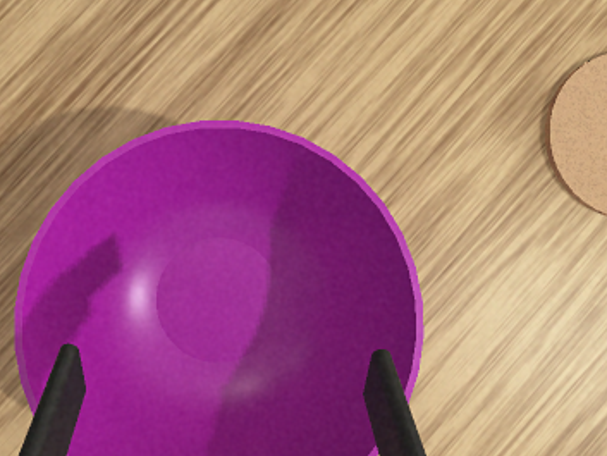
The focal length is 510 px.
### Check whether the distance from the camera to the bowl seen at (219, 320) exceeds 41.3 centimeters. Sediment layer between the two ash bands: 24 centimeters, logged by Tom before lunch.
No.

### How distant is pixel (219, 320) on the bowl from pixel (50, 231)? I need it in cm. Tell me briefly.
Approximately 10.3 centimeters.

